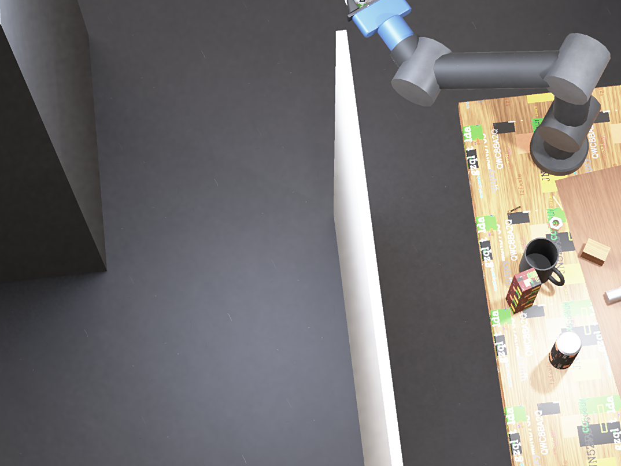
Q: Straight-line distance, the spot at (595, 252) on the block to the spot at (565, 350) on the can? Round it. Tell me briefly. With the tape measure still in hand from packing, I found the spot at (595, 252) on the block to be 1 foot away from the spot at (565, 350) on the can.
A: You said it's 1 foot.
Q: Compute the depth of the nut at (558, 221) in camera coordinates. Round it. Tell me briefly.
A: 14 feet from the camera.
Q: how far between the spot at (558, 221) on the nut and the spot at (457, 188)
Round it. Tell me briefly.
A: It comes to 3 feet.
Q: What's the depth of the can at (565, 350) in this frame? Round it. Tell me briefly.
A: The camera is 13 feet from the can at (565, 350).
